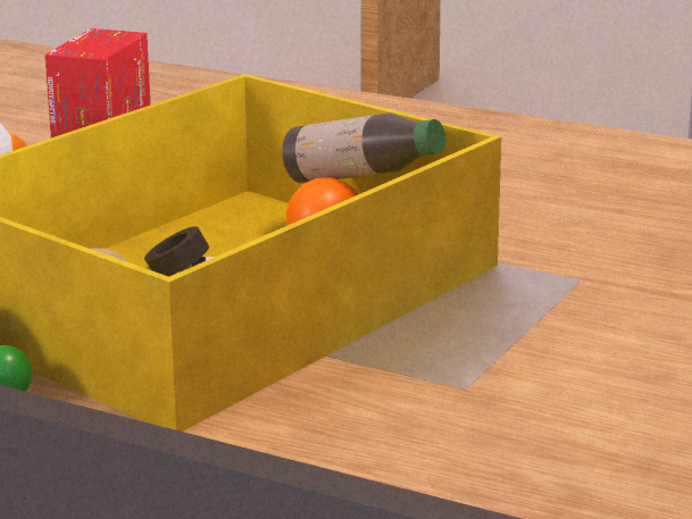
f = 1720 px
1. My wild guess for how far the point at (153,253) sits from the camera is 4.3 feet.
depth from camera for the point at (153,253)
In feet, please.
4.9 feet, roughly.
